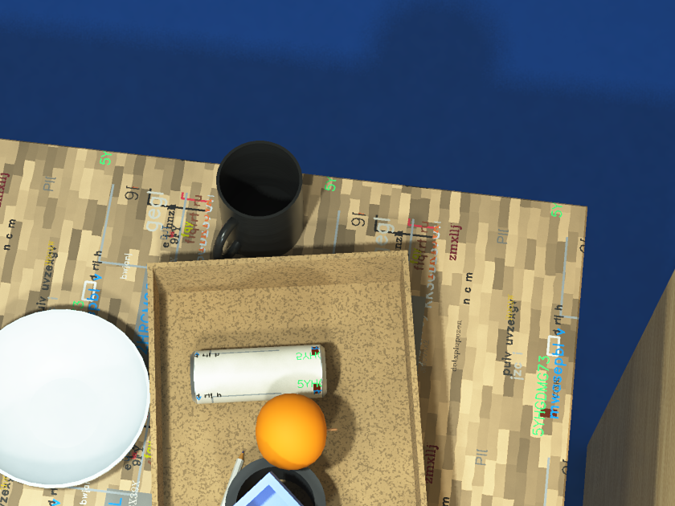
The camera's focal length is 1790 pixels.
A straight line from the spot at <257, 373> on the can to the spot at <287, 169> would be 0.22 metres long.
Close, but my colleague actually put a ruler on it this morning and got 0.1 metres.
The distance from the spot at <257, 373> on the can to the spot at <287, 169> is 0.1 metres.
